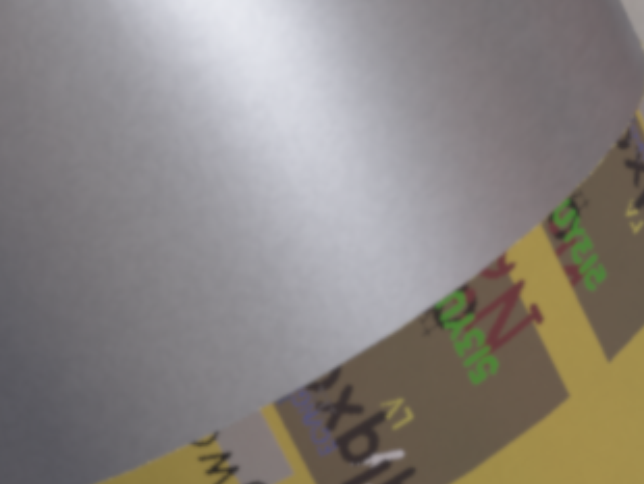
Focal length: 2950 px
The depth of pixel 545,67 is 185 mm.
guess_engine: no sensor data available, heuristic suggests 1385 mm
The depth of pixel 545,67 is 185 mm.
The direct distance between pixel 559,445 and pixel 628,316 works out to 10 mm.
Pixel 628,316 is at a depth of 188 mm.
